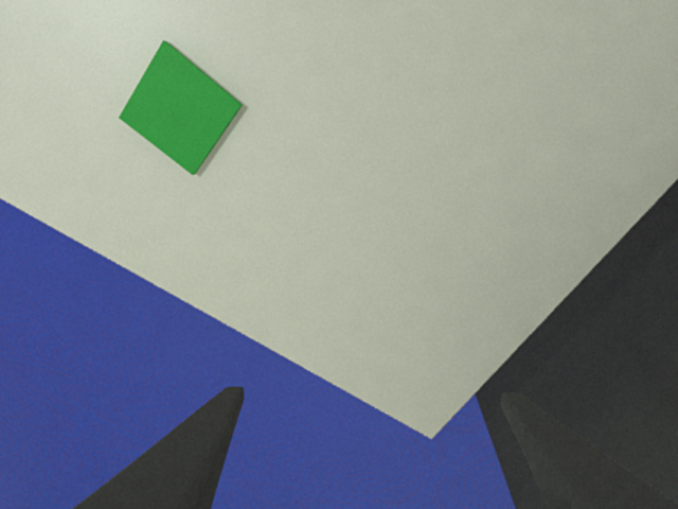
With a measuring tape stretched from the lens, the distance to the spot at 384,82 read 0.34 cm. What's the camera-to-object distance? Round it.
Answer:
That 0.34 cm doesn't fit this picture. I'd estimate 0.34m.
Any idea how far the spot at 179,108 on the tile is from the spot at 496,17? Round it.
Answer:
I get 0.27m.
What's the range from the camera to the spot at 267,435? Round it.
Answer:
Estimated at 1.39m.
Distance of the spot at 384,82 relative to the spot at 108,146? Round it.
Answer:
About 0.25m.
